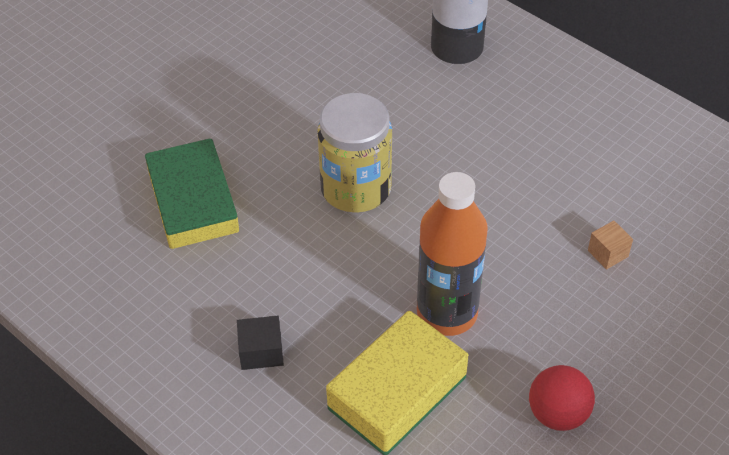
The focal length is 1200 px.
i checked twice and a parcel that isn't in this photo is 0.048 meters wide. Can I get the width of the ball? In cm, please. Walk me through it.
Depth ≈ 103.5 cm
Edge pixels: (538, 374), (585, 421)
Apparent size = √((585 − 538)² + (421 − 374)²) = 66 px
Real size = depth × apparent size / focal length = 103.5 × 66 / 1200 = 5.7 cm
